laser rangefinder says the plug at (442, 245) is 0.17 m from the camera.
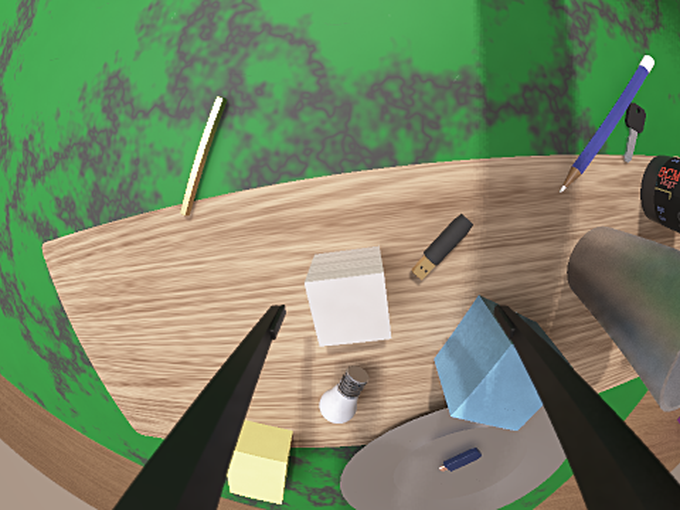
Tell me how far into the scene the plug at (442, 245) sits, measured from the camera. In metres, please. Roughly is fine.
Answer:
It's 0.17 m away.
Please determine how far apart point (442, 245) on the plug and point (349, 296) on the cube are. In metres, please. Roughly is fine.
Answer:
0.06 m
